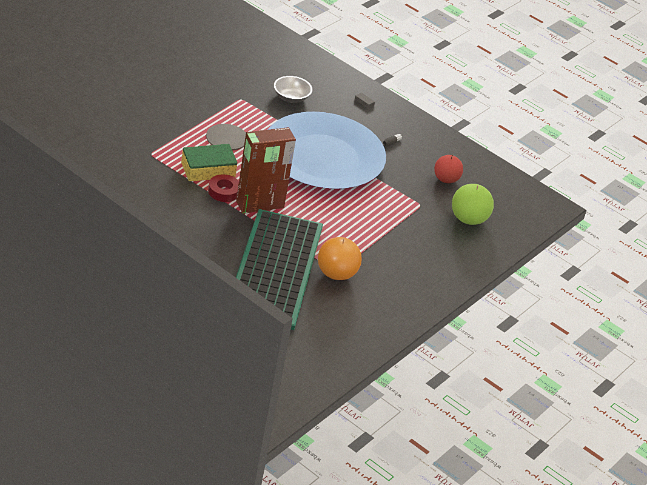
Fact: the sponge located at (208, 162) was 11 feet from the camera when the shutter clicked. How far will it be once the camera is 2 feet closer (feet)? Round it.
9
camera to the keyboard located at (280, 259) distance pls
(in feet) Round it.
10
